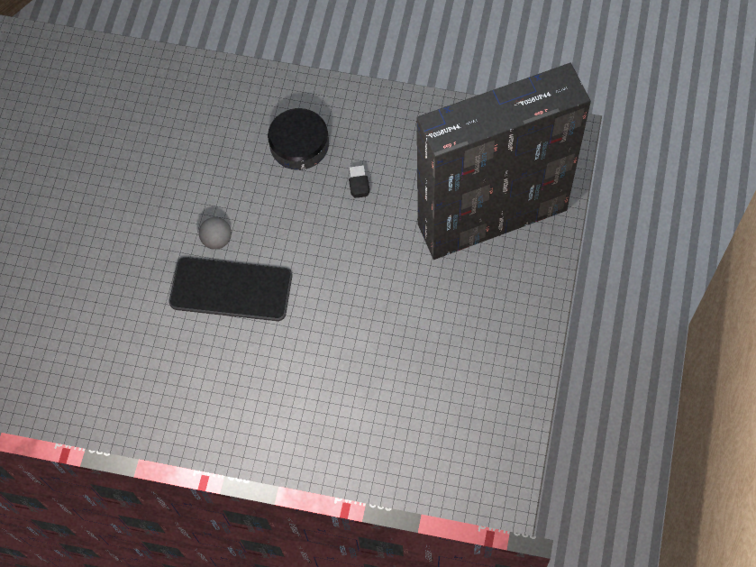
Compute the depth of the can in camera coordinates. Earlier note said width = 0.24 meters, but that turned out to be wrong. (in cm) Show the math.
Actual size ≈ 8.2 cm
Edges: (270, 144), (327, 133)
Apparent size = √((327 - 270)² + (144 - 133)²) = 58 px
Focal length ≈ 1380 px
Distance = focal length × actual size / apparent size = 1380 × 8.2 / 58 = 195.1 cm
